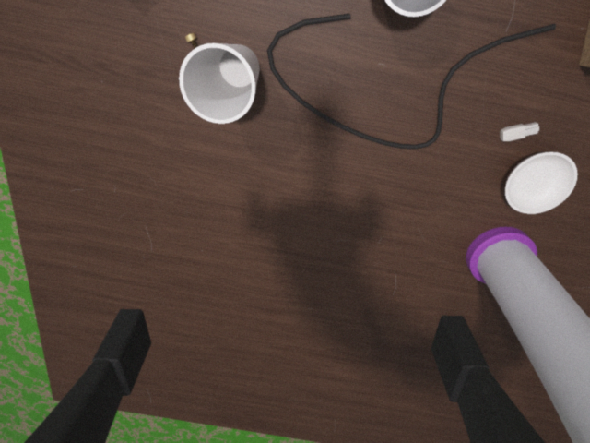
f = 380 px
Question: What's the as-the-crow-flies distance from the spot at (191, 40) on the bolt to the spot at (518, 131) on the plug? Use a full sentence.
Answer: A string stretched from the spot at (191, 40) on the bolt to the spot at (518, 131) on the plug would measure 39.3 cm.

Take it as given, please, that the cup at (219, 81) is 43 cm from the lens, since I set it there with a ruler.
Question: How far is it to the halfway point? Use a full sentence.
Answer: That would be 21.5 cm.

